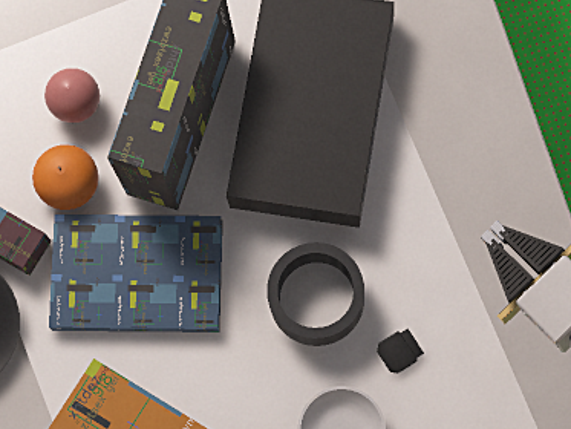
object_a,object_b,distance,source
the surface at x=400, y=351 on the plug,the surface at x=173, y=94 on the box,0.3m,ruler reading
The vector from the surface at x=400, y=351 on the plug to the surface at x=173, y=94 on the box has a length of 0.3m.
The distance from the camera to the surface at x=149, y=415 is 1.6m.
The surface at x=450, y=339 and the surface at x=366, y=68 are 0.25m apart.
